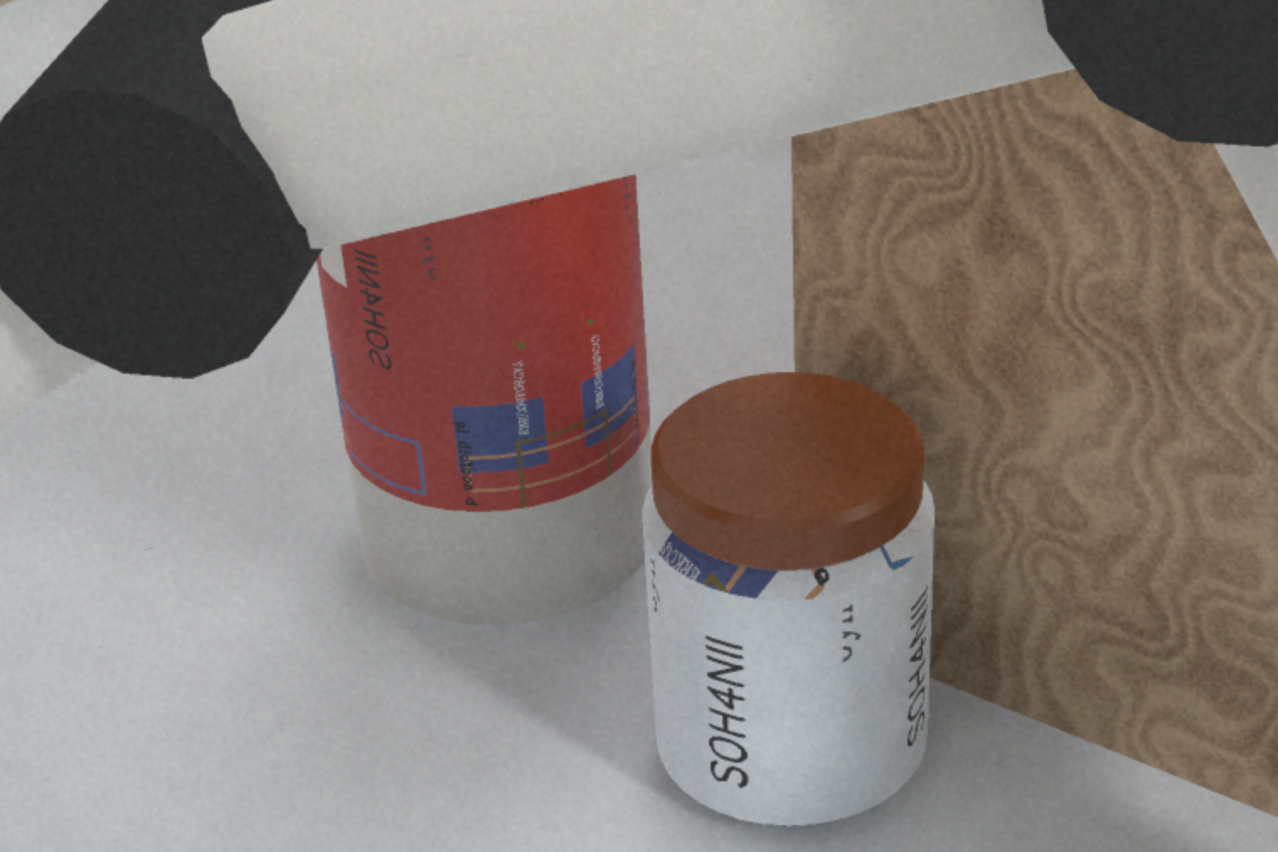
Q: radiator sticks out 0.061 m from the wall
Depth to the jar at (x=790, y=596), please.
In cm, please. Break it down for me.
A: True span ≈ 6.9 cm
Edge pixels: (649, 599), (930, 599)
Apparent span = 930 - 649 = 281 px
Focal length ≈ 2330 px
Depth = focal length * true span / apparent span = 2330 * 6.9 / 281 = 57.2 cm
